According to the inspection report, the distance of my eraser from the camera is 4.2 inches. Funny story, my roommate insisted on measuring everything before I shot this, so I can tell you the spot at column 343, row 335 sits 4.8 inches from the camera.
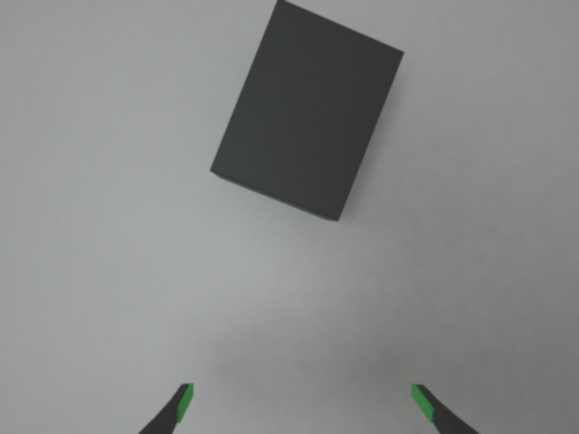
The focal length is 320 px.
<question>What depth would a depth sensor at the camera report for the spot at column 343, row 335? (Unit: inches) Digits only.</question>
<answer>4.8</answer>
